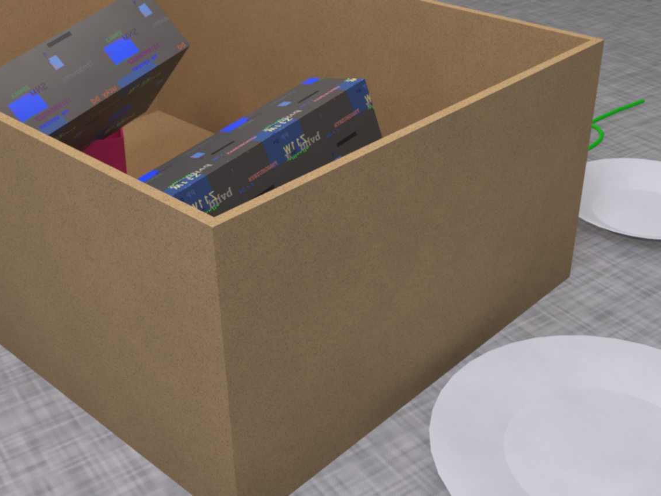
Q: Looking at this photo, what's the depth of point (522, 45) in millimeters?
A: ~746 mm.
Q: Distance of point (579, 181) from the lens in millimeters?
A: ~758 mm.
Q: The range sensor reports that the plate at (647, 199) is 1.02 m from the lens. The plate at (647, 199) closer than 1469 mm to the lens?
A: Yes.
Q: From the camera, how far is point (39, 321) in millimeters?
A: ~722 mm.
